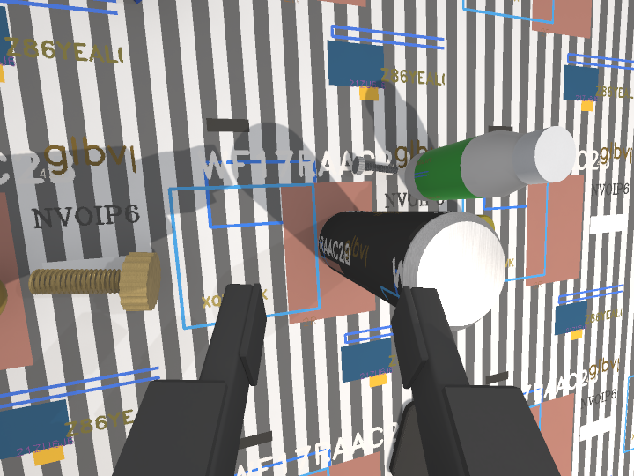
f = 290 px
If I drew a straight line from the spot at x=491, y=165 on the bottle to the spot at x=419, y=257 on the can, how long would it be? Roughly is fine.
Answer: 10cm.
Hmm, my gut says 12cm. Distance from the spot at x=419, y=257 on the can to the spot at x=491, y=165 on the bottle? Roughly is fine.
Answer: 10cm.
